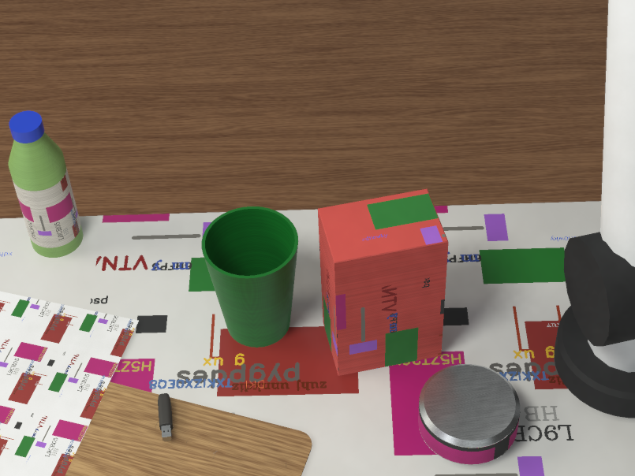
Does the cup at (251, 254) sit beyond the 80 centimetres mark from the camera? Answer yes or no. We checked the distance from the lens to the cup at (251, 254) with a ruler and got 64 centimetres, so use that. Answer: no
